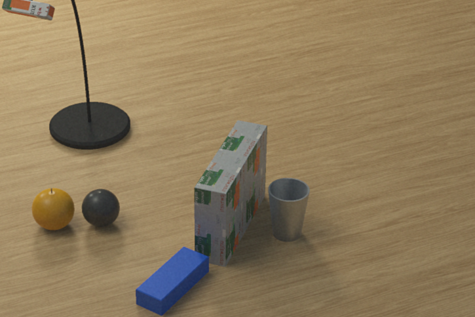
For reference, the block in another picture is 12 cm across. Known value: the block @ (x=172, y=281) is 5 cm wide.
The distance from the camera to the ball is 177 cm.
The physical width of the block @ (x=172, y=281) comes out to 5 cm.
